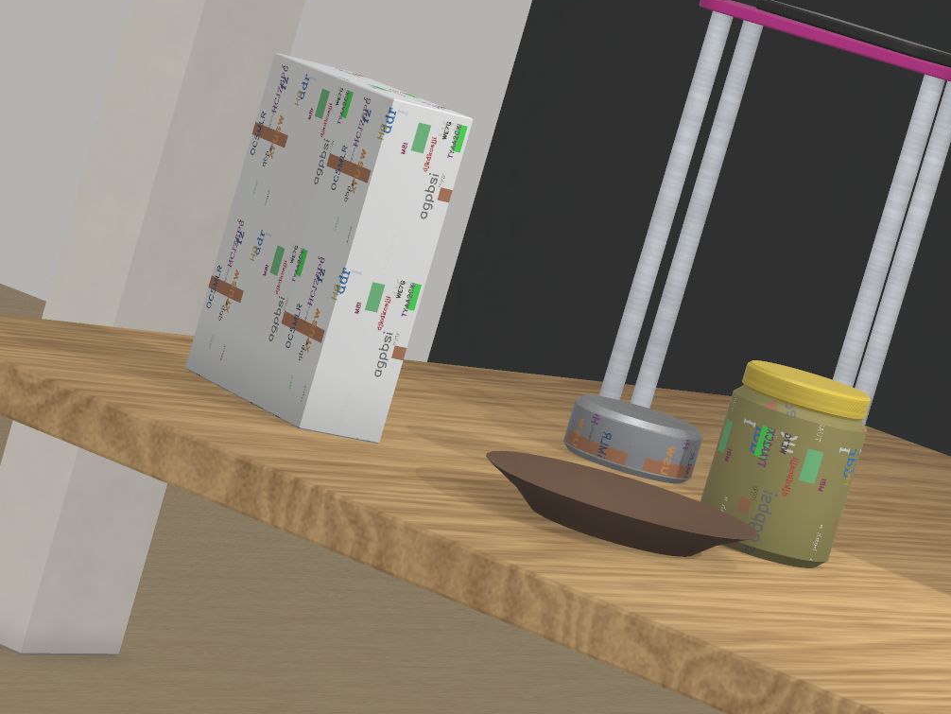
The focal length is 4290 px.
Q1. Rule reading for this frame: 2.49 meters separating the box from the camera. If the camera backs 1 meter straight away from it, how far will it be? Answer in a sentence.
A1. That comes to 3.49 meters.

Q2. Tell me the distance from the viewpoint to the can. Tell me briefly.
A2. Depth: 2.7 meters.

